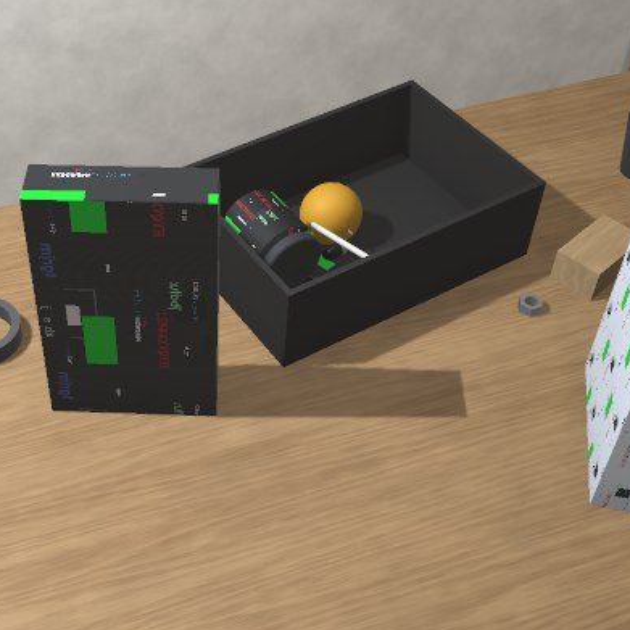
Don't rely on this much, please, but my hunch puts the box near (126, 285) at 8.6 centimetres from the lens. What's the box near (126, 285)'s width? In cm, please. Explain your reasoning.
Distance from the camera ≈ 114.6 cm
Edge pixels: (35, 289), (218, 291)
Size in pixels = √((218 − 35)² + (291 − 289)²) = 183 px
Focal length ≈ 1120 px
Physical size = distance from the camera × size in pixels / focal length = 114.6 × 183 / 1120 = 18.7 cm
